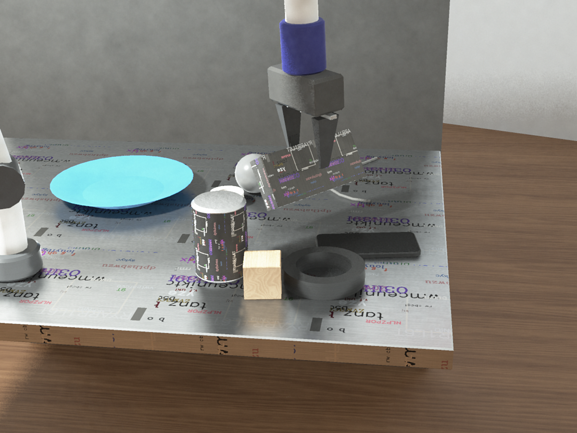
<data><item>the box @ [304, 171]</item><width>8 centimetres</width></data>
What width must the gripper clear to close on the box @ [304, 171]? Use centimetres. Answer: 8 centimetres
